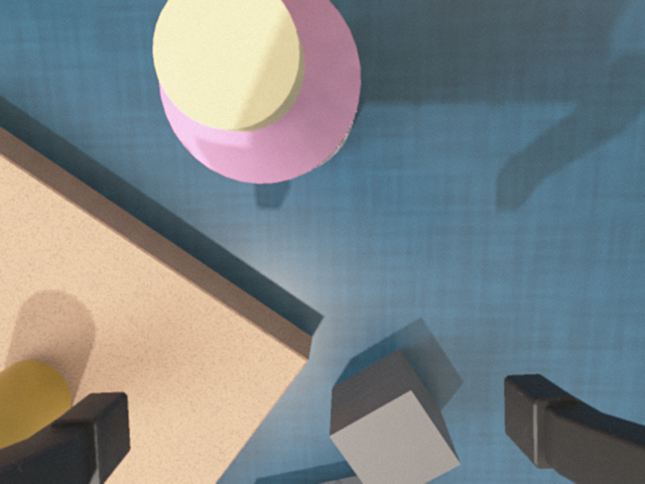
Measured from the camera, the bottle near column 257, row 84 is 9.3 centimeters away.
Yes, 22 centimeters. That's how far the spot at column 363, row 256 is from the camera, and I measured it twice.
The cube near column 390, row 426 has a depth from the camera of 19.2 centimeters.
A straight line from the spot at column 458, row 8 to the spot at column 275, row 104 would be 14.4 centimeters long.
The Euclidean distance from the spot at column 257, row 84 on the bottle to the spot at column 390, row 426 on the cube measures 15.4 centimeters.
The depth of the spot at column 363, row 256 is 22 centimeters.
